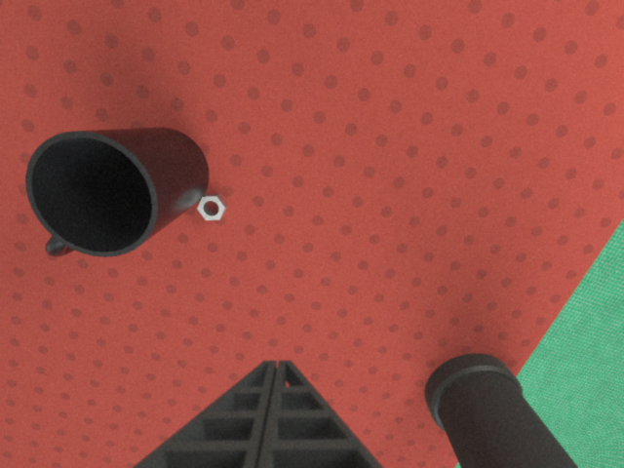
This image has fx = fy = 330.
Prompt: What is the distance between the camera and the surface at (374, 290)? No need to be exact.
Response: The surface at (374, 290) has a depth from the camera of 30 centimetres.

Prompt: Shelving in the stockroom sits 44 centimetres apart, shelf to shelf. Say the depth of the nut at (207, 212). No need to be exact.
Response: The nut at (207, 212) sits 27 centimetres from the camera.

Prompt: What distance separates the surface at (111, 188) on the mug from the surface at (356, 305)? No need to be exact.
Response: The direct distance between the surface at (111, 188) on the mug and the surface at (356, 305) works out to 22 centimetres.

